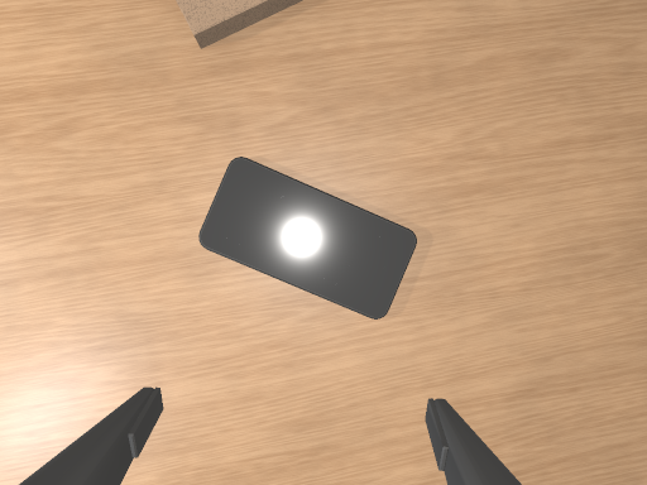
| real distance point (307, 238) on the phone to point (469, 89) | 17cm. |
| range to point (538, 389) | 31.8cm. |
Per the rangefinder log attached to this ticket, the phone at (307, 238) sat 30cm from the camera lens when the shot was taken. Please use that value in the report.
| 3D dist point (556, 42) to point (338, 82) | 17.7cm. |
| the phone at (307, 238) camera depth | 30cm. |
